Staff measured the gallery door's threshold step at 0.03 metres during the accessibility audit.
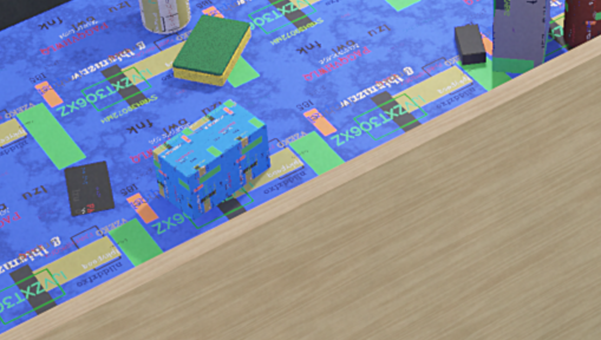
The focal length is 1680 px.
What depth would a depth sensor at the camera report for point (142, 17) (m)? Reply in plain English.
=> The depth of point (142, 17) is 2.26 metres.
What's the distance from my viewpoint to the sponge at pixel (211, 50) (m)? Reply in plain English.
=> The sponge at pixel (211, 50) has a depth from the camera of 2.19 metres.
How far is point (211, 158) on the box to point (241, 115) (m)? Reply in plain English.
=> The Euclidean distance from point (211, 158) on the box to point (241, 115) measures 0.08 metres.
